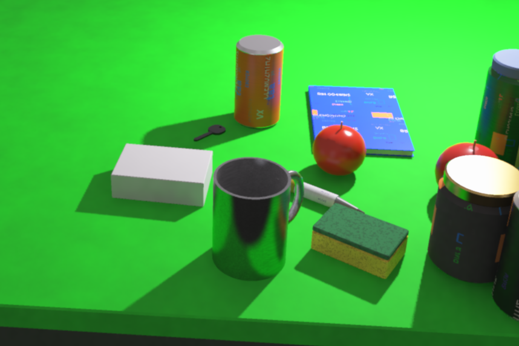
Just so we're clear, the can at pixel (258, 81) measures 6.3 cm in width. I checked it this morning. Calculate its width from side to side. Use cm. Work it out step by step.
Actual size ≈ 6.3 cm (from the question)
No estimate is needed, so the answer is 6.3 cm.
